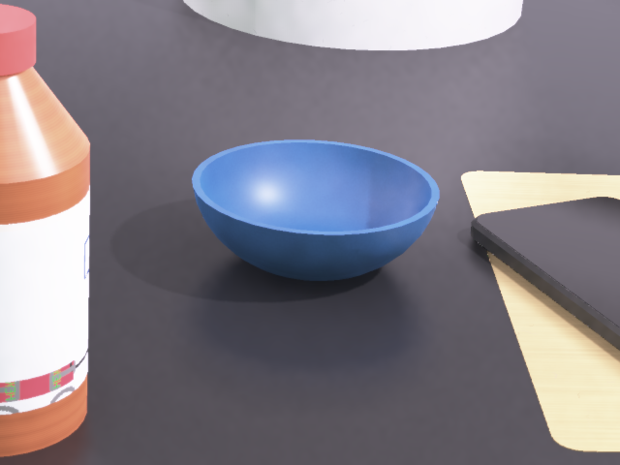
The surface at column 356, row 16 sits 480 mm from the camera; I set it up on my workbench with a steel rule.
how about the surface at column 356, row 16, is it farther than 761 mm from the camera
No.
